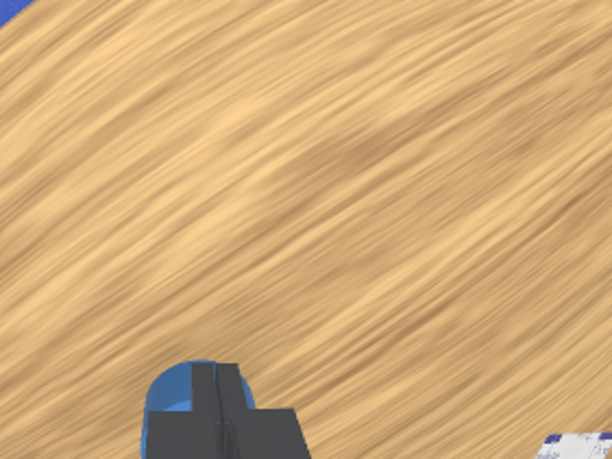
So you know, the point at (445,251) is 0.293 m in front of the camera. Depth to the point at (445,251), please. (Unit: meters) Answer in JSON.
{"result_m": 0.293}
